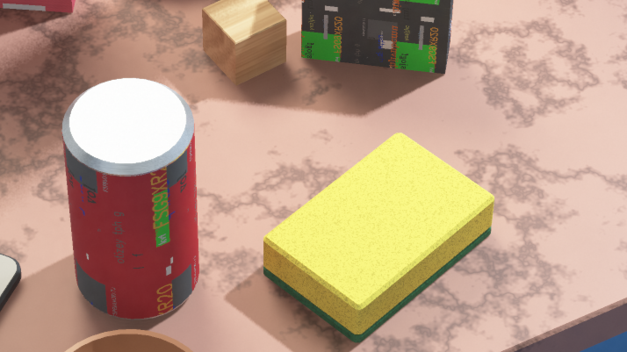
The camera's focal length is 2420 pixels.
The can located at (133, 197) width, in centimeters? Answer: 6.4 centimetres
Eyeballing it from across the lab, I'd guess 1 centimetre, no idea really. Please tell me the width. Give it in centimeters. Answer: 6.4 centimetres
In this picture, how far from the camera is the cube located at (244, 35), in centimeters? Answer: 136.4 centimetres
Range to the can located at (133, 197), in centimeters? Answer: 119.6 centimetres
